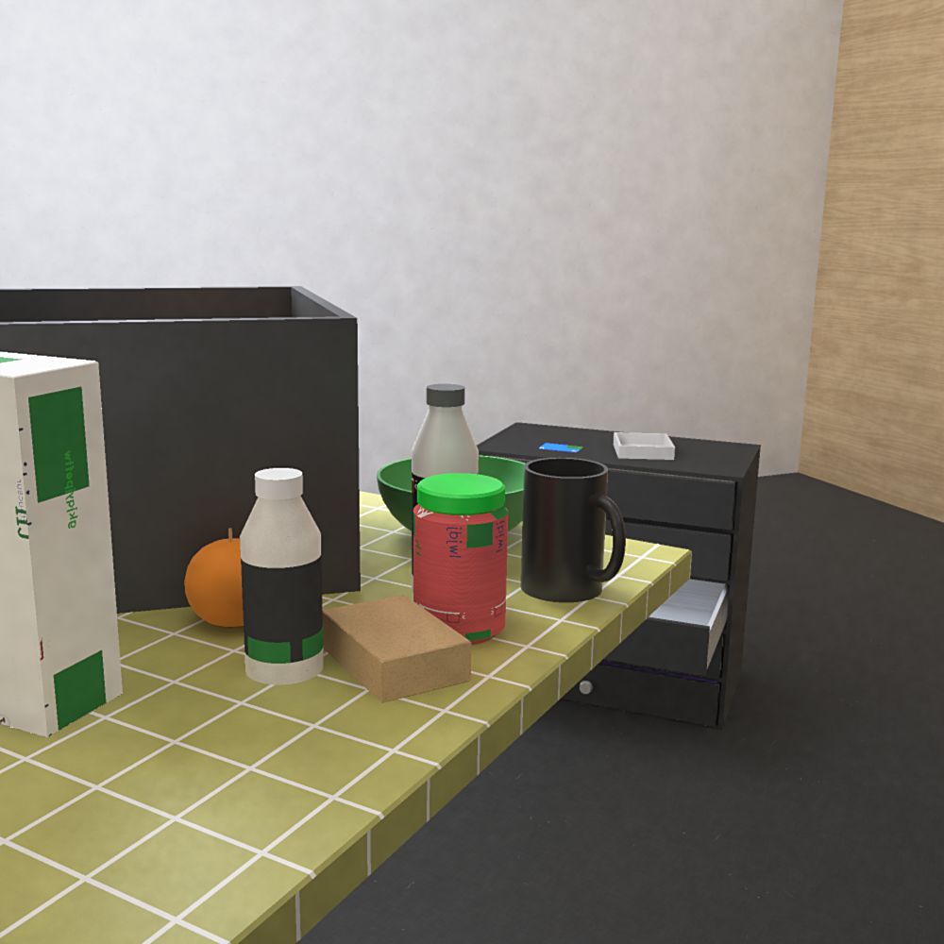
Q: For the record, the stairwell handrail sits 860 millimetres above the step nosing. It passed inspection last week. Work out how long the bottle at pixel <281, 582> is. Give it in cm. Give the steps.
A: Distance ≈ 68.3 cm
Edges: (277, 468), (285, 683)
Apparent size = √((285 - 277)² + (683 - 468)²) = 215 px
Focal length ≈ 1060 px
True size = distance × apparent size / focal length = 68.3 × 215 / 1060 = 13.9 cm
